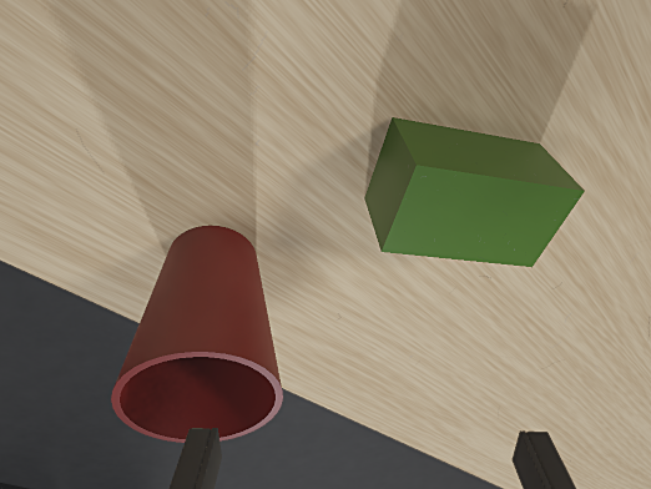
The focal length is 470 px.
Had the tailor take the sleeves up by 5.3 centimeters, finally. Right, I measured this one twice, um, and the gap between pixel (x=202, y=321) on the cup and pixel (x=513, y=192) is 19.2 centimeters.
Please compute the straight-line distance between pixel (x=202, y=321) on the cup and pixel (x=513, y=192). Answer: 19.2 centimeters
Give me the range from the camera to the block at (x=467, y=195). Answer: 27 centimeters
